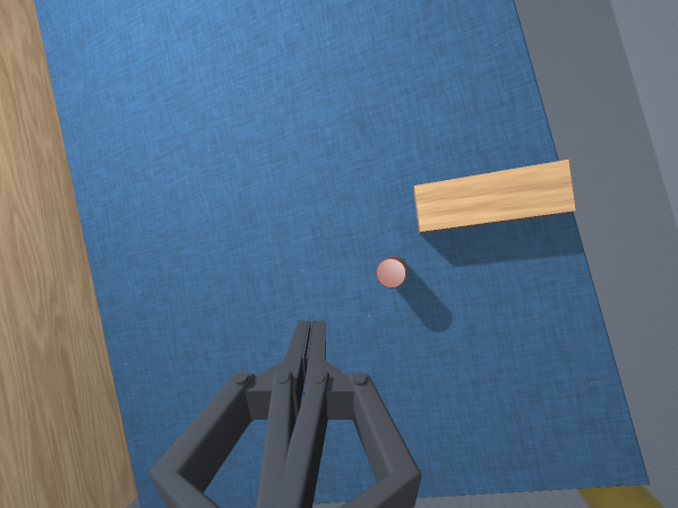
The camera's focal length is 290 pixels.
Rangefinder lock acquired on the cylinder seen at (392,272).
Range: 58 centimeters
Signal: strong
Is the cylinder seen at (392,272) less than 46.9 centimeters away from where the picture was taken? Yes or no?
No

